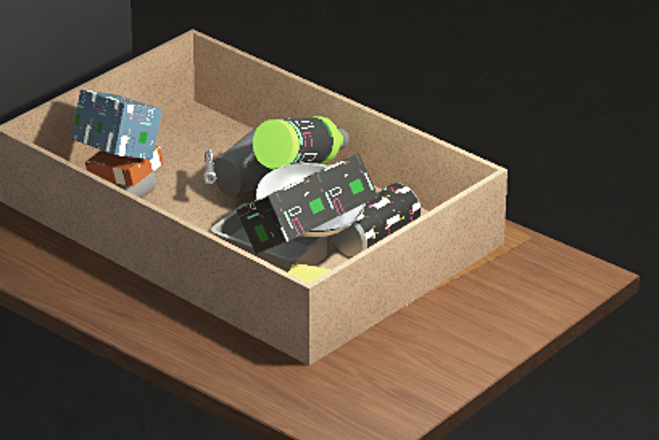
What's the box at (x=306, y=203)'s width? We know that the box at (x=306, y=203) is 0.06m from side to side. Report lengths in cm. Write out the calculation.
Actual size ≈ 6.0 cm, as given
No estimate is needed, so the answer is 6.0 cm.
